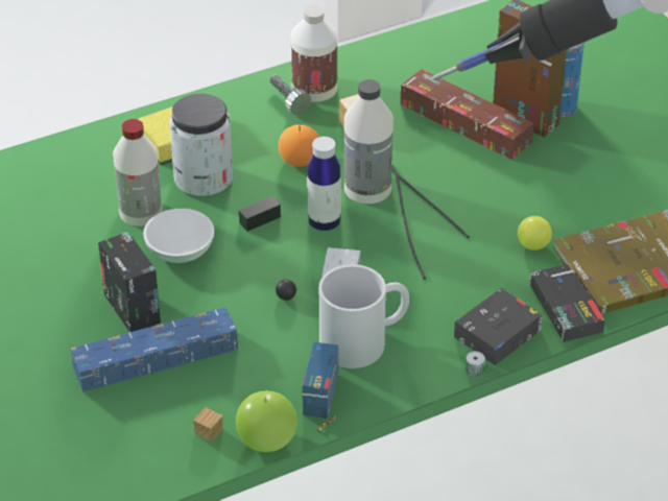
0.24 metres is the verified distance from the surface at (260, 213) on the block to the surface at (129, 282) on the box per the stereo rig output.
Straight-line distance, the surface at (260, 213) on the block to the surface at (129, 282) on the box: 0.24 metres.
